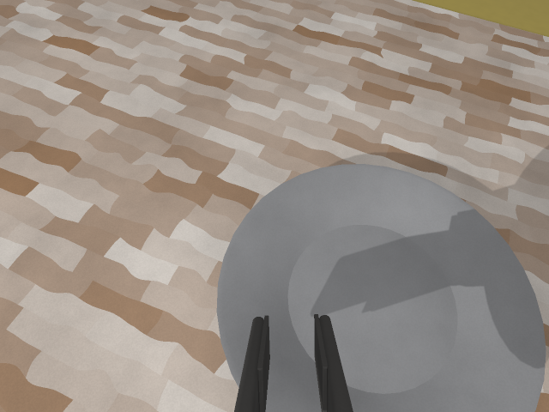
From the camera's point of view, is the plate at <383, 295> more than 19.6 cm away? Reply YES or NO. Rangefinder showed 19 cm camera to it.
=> NO
